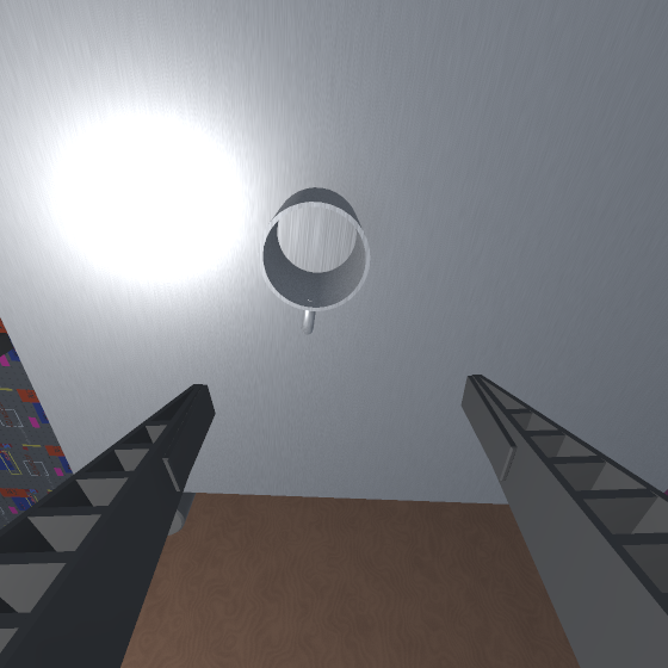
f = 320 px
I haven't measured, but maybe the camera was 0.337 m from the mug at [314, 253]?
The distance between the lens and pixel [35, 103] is 0.239 m.
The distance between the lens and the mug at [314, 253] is 0.296 m.
